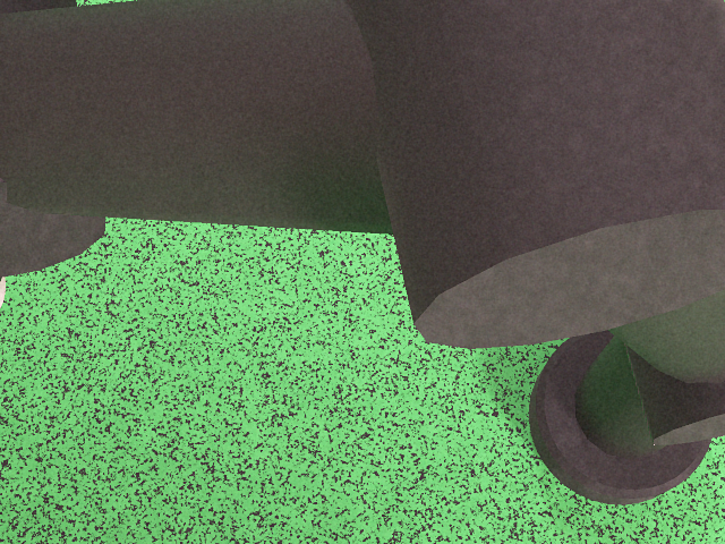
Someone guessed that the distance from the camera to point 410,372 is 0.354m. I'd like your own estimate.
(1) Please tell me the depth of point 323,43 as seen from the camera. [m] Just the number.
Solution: 0.229
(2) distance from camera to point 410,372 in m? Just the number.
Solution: 0.652
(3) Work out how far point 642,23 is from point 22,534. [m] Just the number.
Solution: 0.521
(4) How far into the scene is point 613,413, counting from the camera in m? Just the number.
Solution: 0.542
